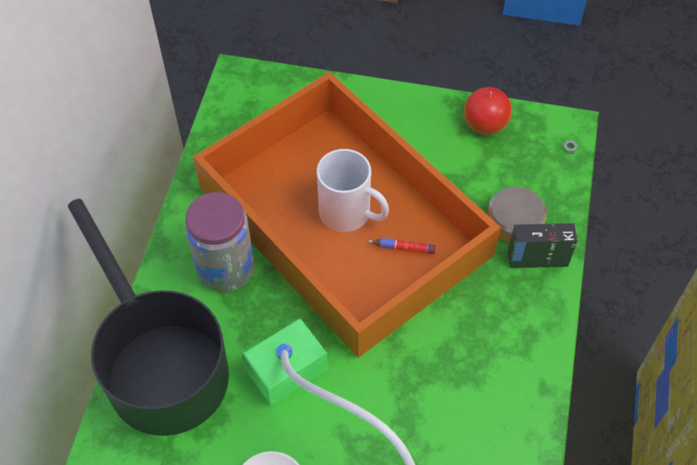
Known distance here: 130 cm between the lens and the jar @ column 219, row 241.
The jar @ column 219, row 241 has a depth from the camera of 130 cm.
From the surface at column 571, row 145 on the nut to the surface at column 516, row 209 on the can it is 18 cm.
